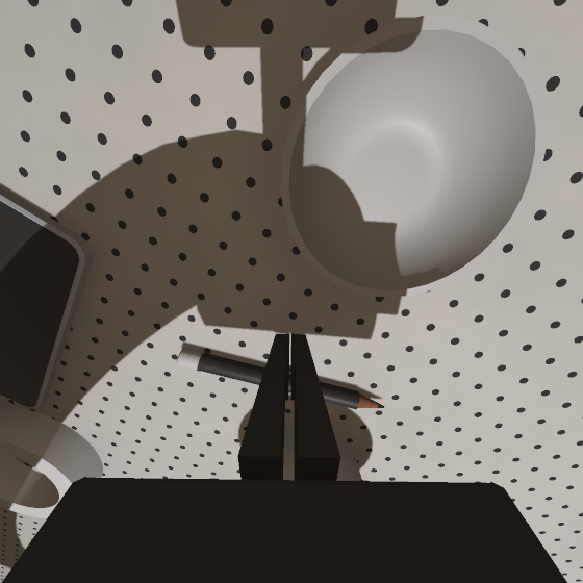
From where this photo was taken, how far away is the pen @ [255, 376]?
about 5.8 inches
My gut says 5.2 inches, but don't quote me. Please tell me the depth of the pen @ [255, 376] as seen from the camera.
about 5.8 inches
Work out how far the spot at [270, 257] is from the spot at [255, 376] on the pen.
about 2.9 inches
